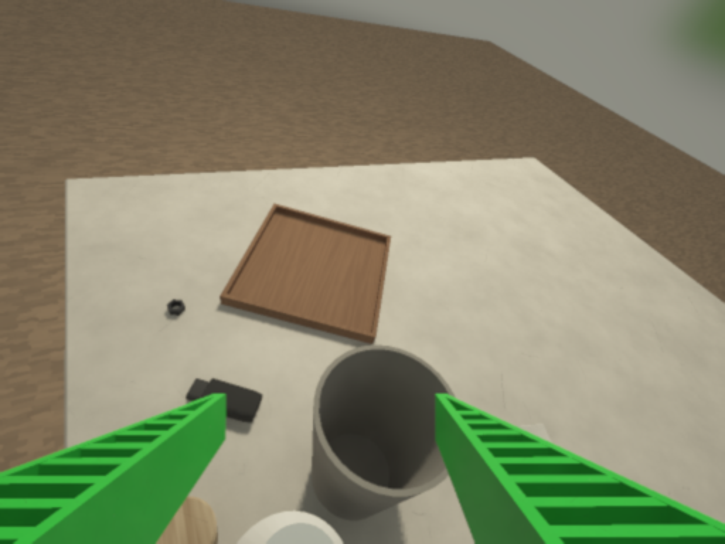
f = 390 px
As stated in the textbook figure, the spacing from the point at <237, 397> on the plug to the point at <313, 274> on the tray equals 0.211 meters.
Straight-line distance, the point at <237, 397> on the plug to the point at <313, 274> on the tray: 0.211 meters.
